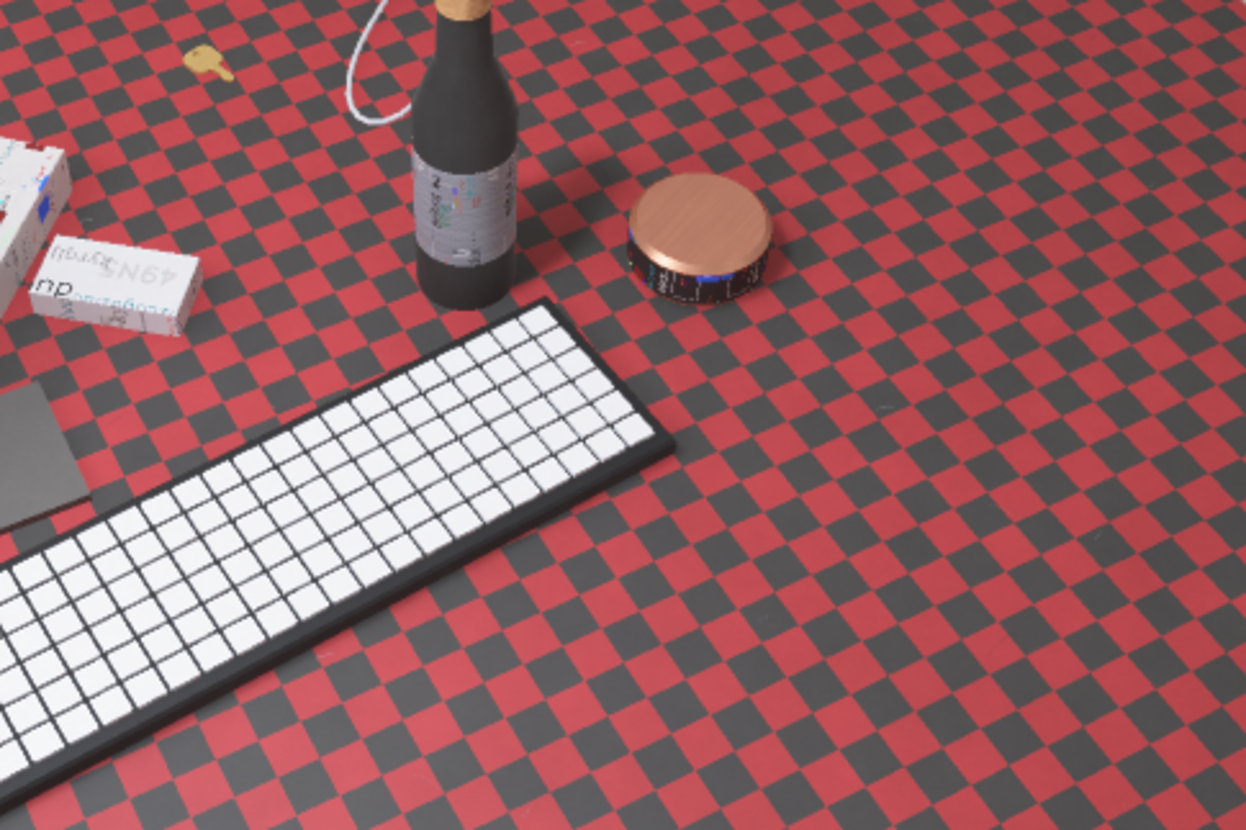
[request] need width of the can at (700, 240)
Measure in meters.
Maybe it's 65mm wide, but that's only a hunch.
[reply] Approximately 0.083 metres.
